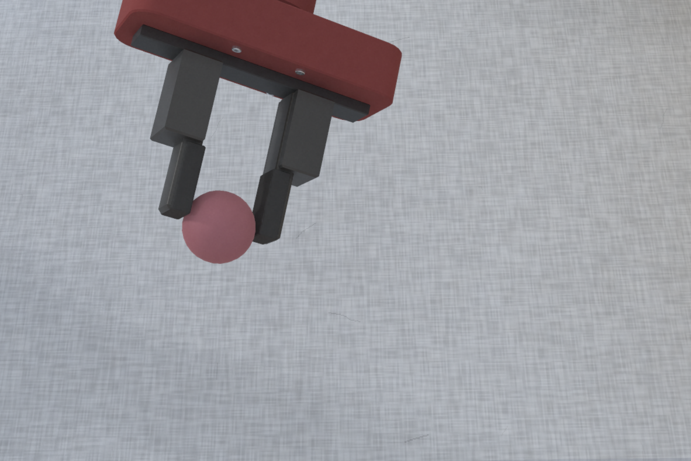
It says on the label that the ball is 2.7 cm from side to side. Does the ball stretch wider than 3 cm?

no

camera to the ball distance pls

It's 45.1 cm away.

